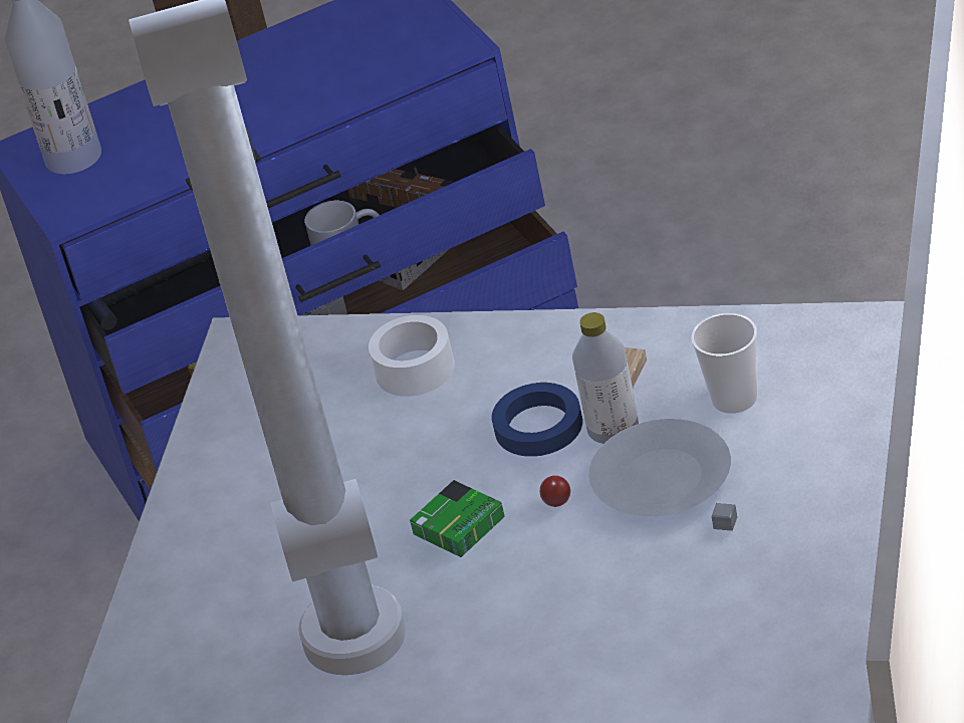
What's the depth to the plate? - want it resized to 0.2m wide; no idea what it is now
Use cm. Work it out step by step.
True size ≈ 16.9 cm
Endpoints: (589, 467), (729, 467)
Size in pixels = 729 - 589 = 140 px
Focal length ≈ 3090 px
Depth = focal length × true size / size in pixels = 3090 × 16.9 / 140 = 373.0 cm
